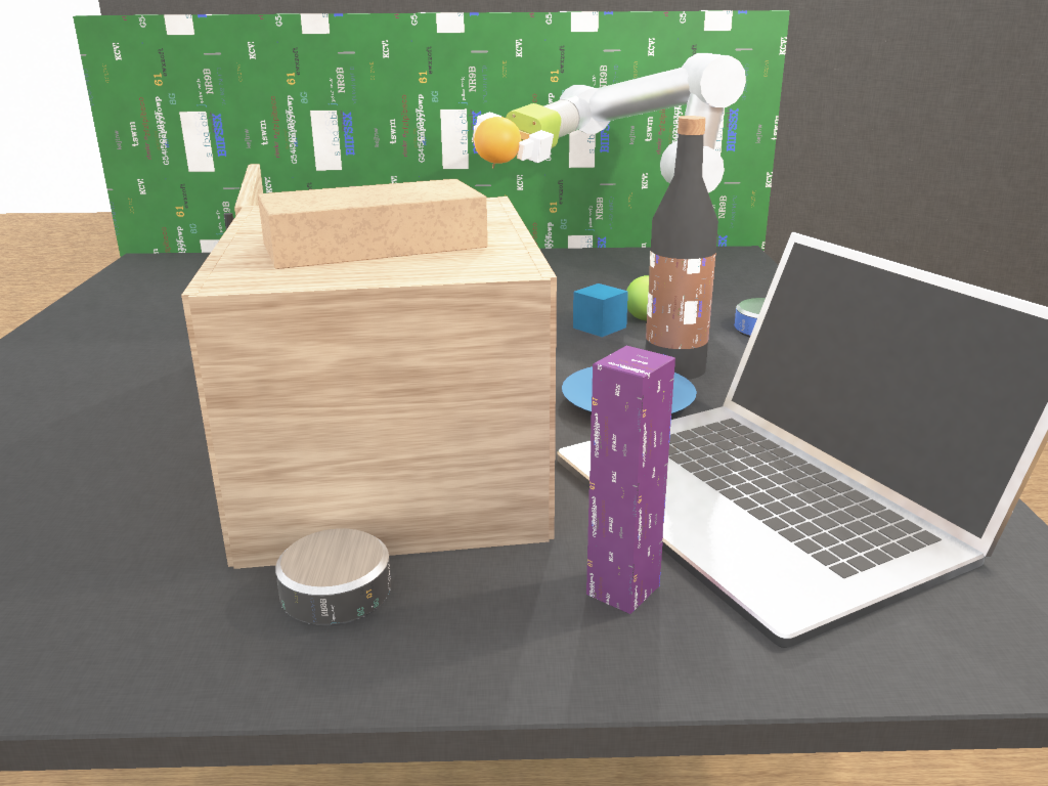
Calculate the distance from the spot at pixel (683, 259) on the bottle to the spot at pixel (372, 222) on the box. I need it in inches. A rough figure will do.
approx. 17 inches

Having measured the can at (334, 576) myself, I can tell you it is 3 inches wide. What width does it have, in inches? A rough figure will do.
3 inches

